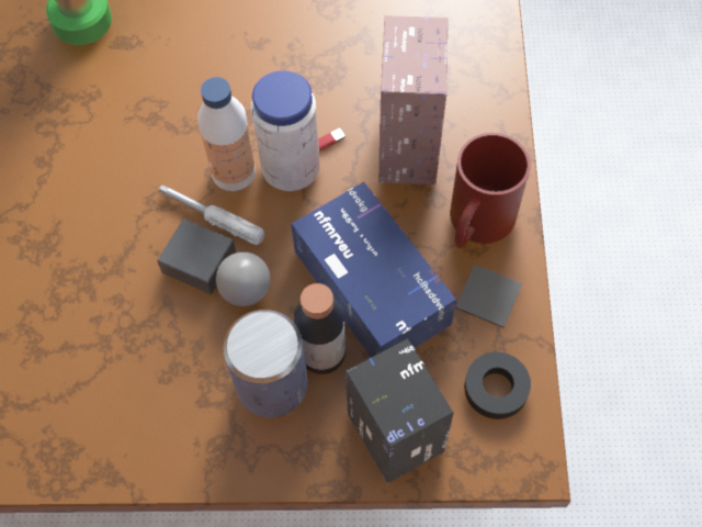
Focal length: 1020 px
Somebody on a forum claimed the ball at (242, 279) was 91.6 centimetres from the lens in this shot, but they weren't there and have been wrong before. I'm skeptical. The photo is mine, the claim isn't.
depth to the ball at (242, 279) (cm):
104.4
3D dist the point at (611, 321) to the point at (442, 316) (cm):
81.1
